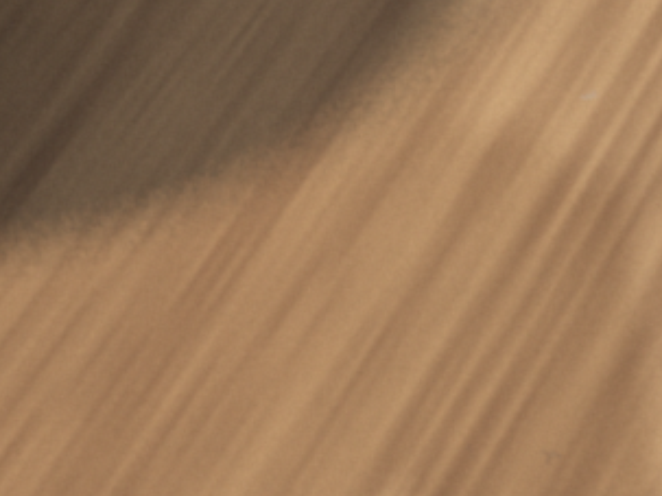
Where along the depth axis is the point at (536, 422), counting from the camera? 14.4 cm
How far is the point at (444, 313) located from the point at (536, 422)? 1.6 cm
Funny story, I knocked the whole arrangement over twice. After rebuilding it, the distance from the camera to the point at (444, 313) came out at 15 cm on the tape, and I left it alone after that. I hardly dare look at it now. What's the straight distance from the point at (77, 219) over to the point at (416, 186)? 4.1 cm
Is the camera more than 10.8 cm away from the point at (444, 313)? Yes
